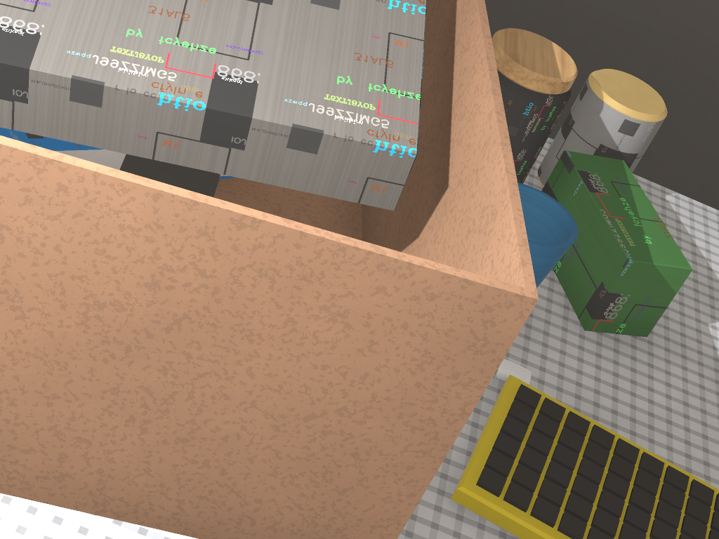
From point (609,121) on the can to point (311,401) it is 20.6 in.
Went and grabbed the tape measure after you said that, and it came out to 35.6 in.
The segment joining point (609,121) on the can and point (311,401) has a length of 35.6 in.
